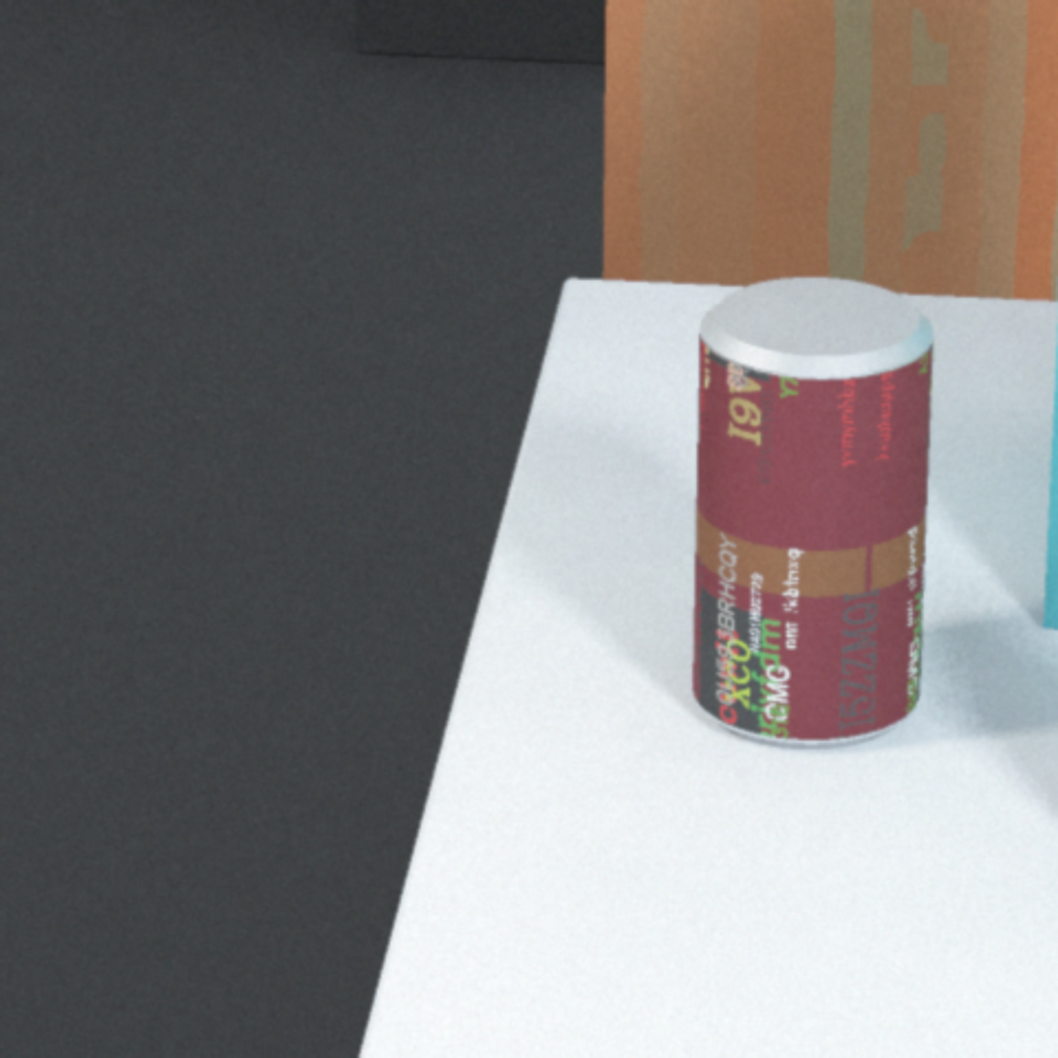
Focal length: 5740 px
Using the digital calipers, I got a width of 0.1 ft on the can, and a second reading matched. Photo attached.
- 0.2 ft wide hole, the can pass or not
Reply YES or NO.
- YES
